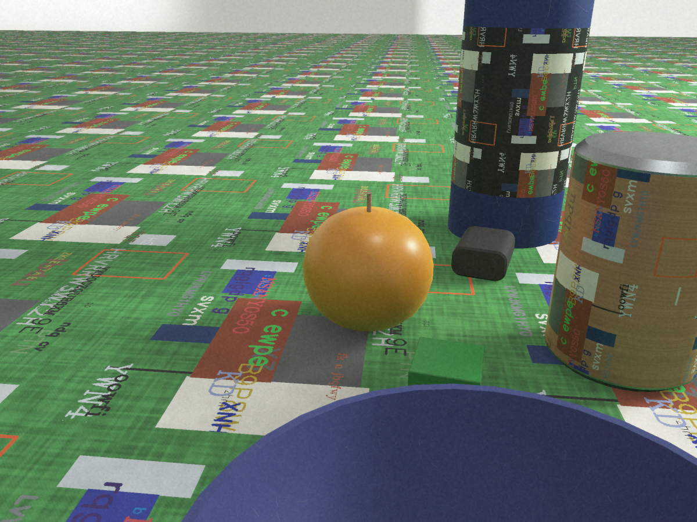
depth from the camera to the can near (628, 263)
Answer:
253 mm
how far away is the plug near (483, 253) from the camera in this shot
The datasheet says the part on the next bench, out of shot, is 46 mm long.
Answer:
384 mm
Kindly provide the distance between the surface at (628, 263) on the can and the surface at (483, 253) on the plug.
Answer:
135 mm
